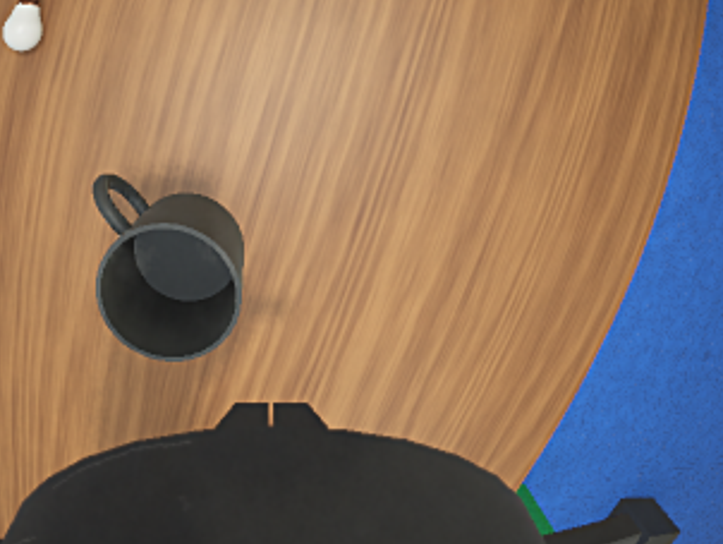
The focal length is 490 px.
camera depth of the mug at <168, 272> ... 13.3 inches
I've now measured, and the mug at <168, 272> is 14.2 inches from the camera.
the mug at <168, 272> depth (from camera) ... 14.2 inches
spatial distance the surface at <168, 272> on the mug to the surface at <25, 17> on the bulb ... 8.9 inches
